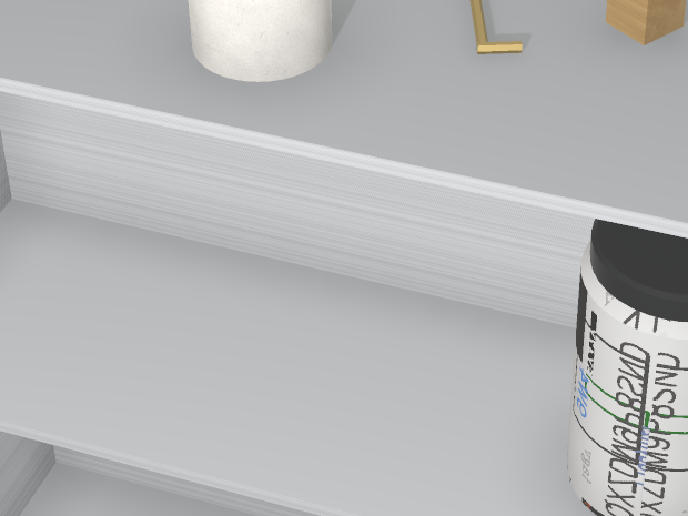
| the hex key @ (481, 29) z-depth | 823 millimetres |
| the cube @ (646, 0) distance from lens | 805 millimetres |
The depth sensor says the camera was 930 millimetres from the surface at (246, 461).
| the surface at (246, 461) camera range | 930 millimetres |
